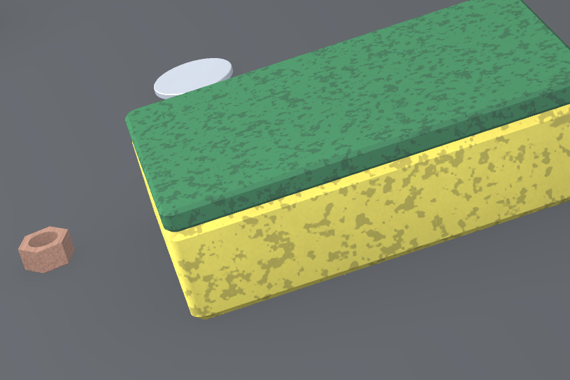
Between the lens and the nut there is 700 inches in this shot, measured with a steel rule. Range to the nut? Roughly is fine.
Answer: 700 inches can't be right. It looks like about 23 inches.
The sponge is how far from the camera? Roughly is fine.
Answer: Somewhere near 20 inches.
